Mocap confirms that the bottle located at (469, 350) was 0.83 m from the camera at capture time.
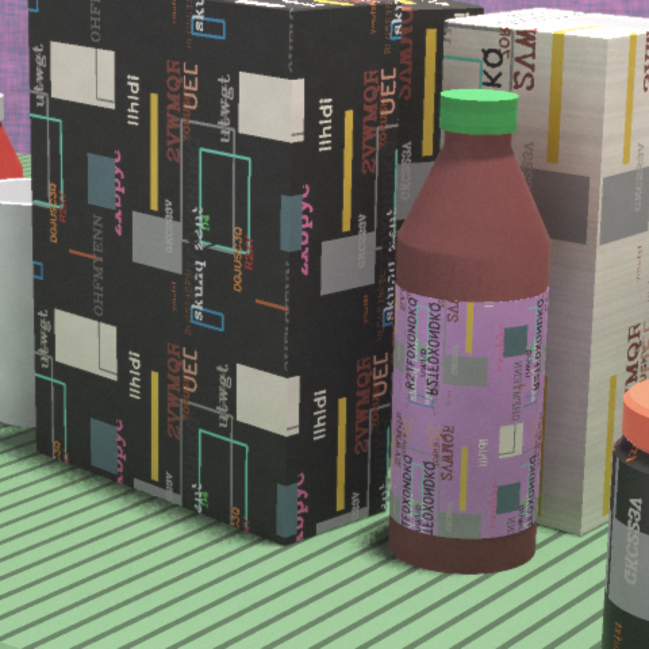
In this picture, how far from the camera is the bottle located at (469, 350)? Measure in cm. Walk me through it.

Depth: about 83.0 cm (given)
So the depth is 83.0 cm.
